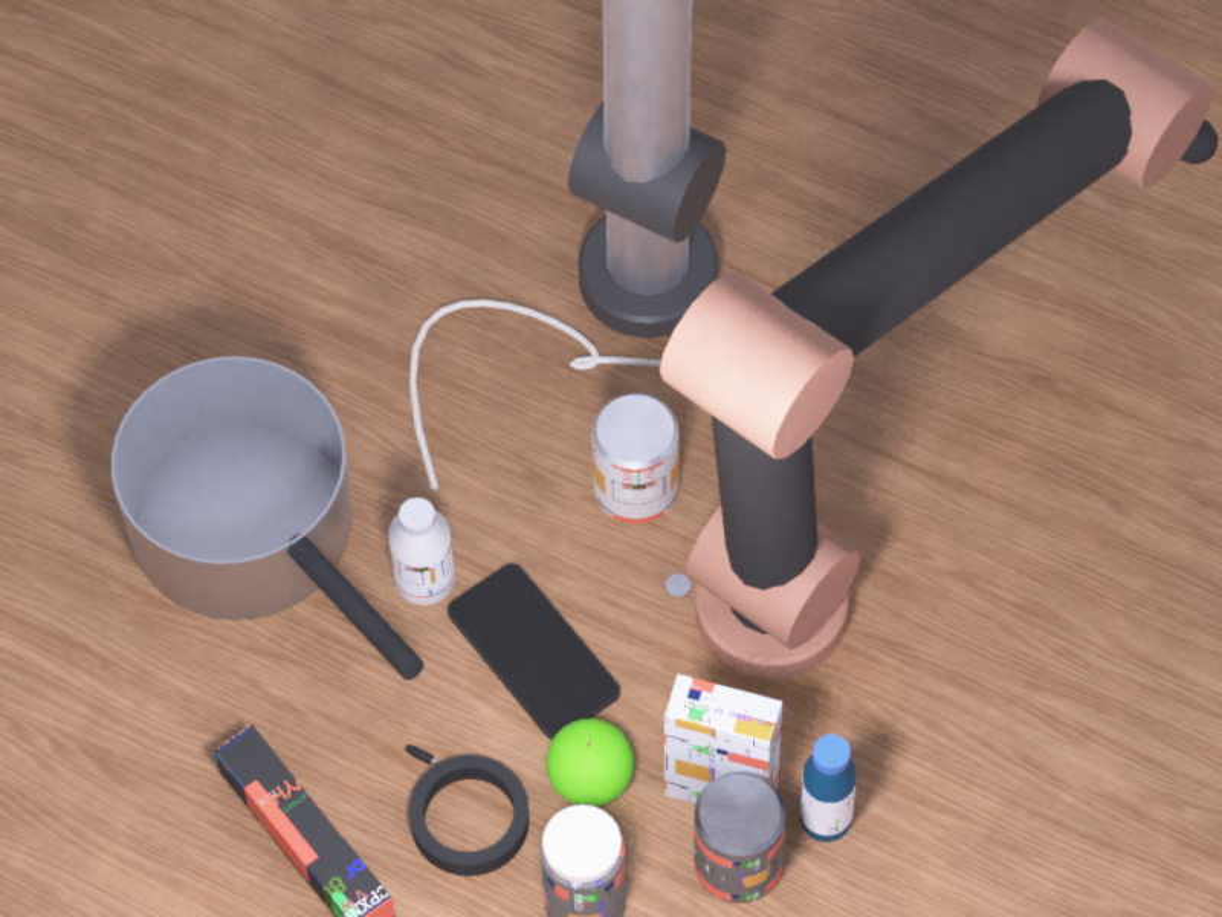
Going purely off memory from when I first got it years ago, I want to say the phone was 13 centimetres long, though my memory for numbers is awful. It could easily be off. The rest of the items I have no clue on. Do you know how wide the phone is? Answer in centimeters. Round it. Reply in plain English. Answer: 8 centimetres, roughly.
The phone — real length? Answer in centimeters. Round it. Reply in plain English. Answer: Around 16 centimetres, longest side.
